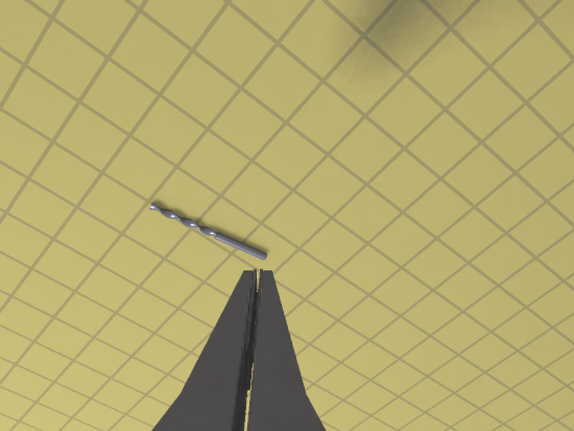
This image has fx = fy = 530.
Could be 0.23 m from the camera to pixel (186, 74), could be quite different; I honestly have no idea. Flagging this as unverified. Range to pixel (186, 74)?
Its depth is about 0.205 m.
